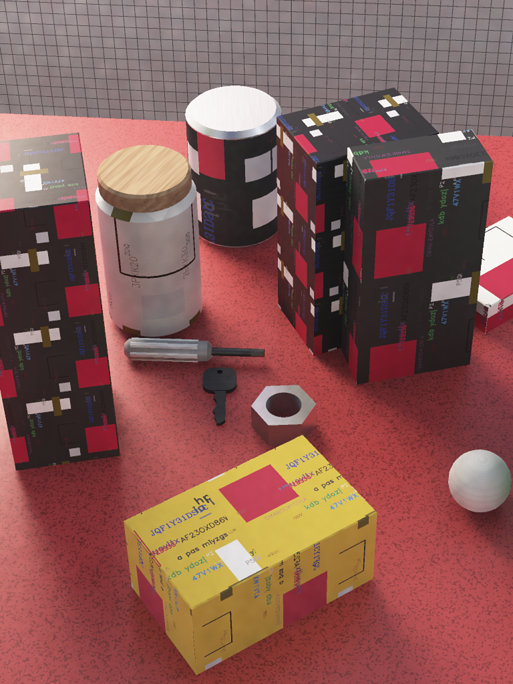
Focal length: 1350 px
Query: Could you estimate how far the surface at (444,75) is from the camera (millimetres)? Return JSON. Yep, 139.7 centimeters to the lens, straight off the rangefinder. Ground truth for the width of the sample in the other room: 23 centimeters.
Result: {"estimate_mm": 1397}
